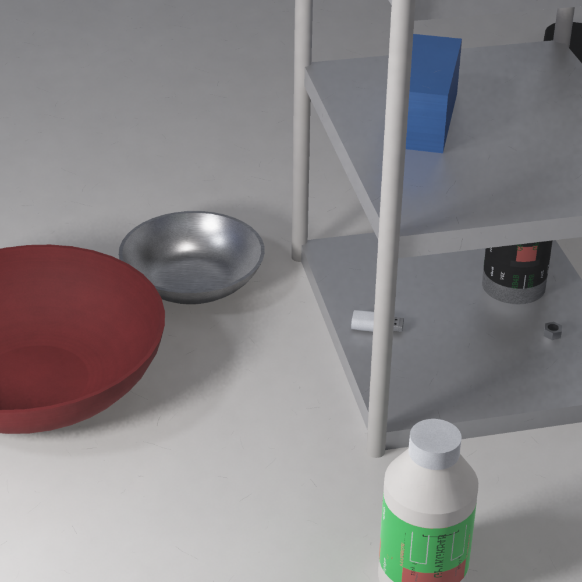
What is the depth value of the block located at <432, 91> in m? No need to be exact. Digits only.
0.94
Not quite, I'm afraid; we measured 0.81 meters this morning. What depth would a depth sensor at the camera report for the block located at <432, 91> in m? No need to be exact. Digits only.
0.81
